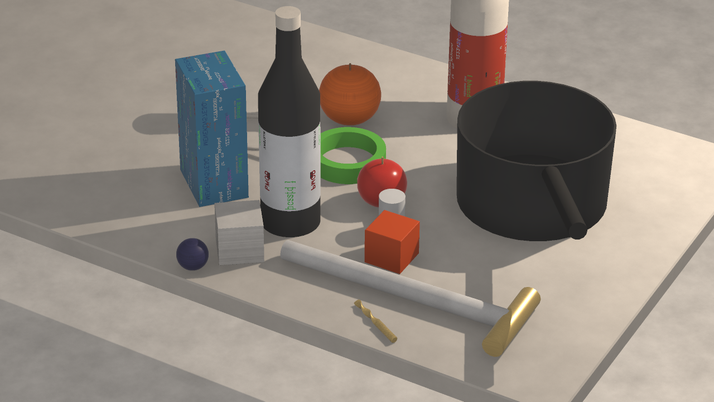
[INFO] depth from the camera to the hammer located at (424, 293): 8.2ft
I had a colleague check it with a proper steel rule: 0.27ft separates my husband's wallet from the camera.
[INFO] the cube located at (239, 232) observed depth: 8.4ft
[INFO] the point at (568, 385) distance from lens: 7.8ft
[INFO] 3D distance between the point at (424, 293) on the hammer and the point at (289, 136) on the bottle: 0.8ft
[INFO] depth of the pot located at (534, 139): 9.1ft
